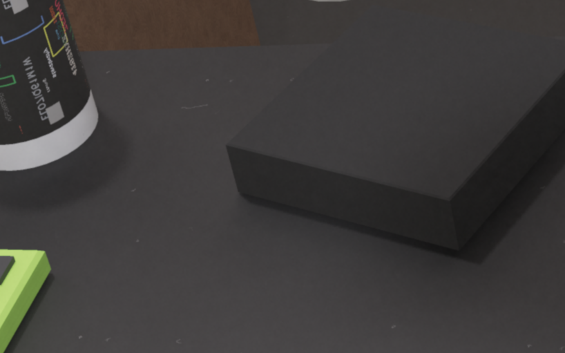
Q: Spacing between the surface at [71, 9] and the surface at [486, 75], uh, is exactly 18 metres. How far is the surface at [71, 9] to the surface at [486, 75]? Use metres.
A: It looks closer to 1.206 metres, so I'd double-check that 18 metres.
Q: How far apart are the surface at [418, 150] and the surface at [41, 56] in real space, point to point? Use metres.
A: ~0.189 metres.
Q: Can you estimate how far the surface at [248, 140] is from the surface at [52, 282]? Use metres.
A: ~0.105 metres.
